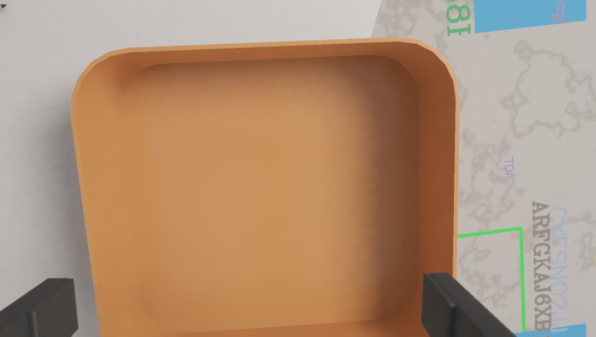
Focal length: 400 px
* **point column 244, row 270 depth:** 273 mm.
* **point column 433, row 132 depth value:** 240 mm.
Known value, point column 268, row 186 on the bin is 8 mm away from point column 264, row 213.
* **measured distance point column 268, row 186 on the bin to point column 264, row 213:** 8 mm.
